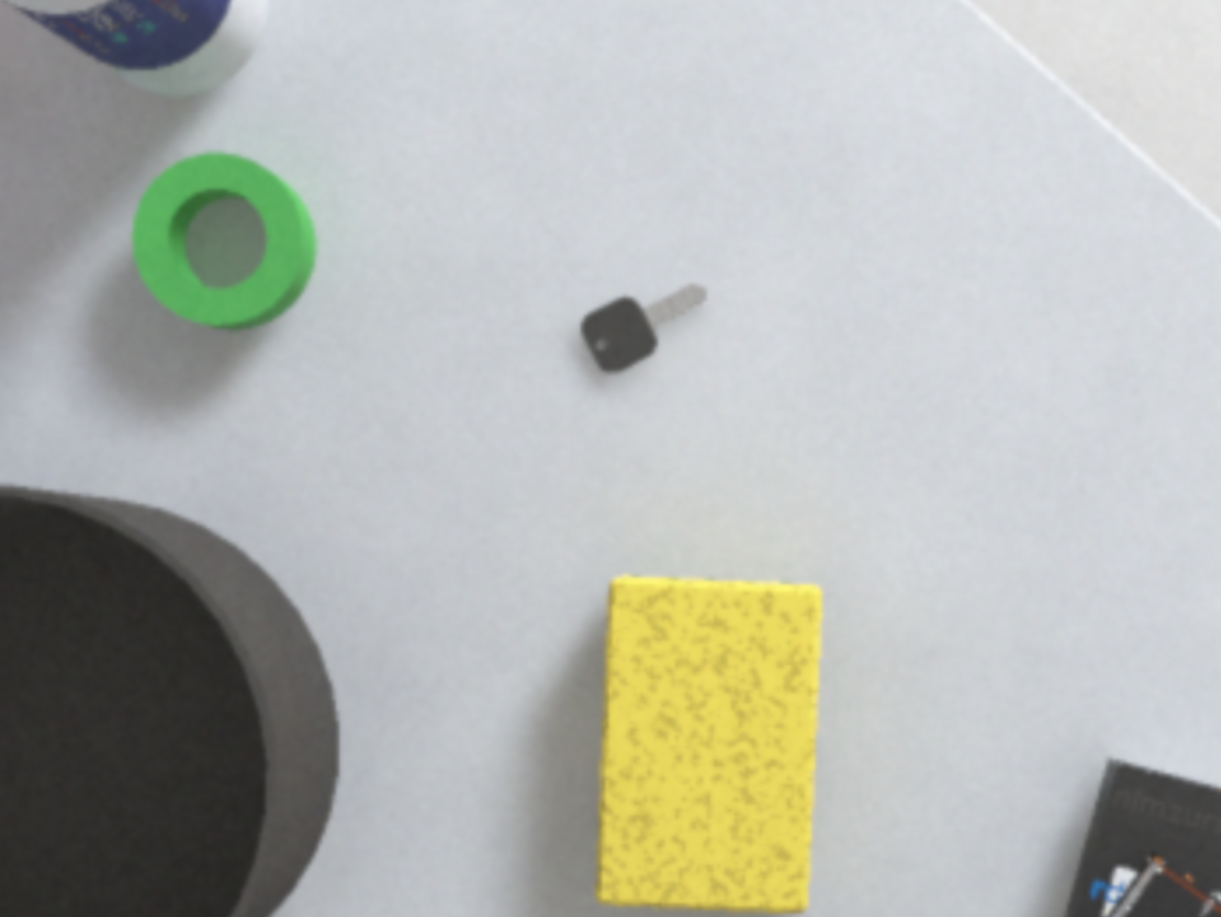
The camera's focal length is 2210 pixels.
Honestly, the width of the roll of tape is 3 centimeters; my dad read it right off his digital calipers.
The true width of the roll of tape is 3 centimeters.
